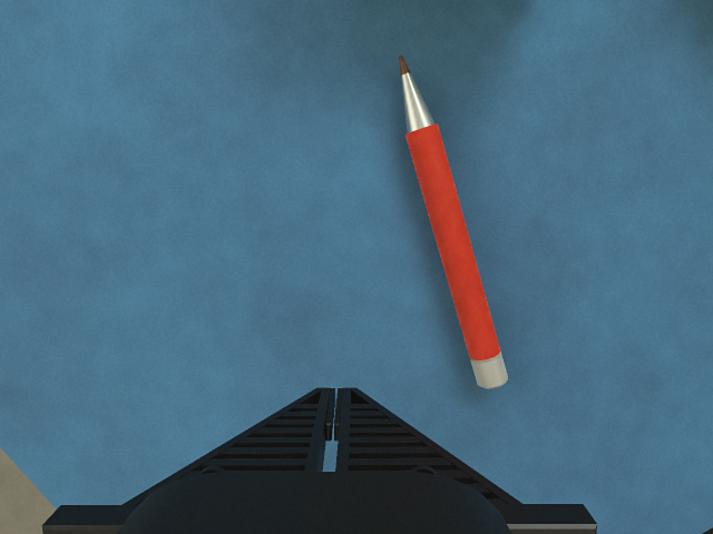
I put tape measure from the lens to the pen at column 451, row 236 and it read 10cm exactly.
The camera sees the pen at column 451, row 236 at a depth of 10cm.
